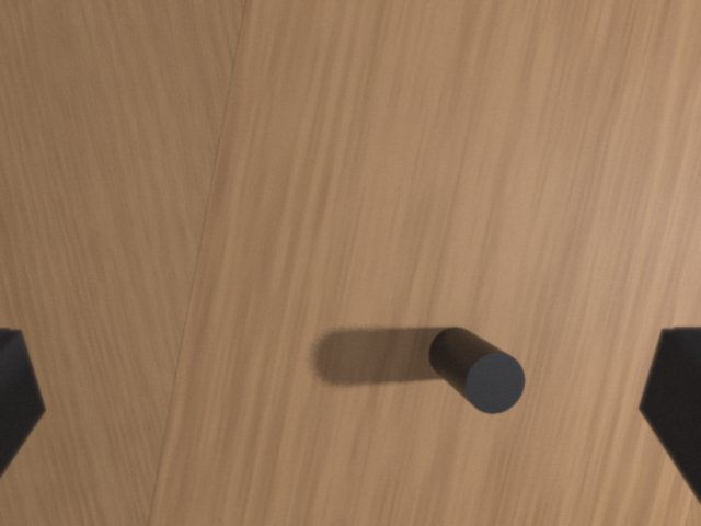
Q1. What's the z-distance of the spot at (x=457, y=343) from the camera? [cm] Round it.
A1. It's roughly 26cm from the lens.

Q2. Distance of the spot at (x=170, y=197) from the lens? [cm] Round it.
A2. Estimated at 25cm.

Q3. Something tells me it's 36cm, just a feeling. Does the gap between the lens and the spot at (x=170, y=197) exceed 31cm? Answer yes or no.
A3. No.

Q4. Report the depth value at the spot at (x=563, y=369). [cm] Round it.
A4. It's 30cm away.

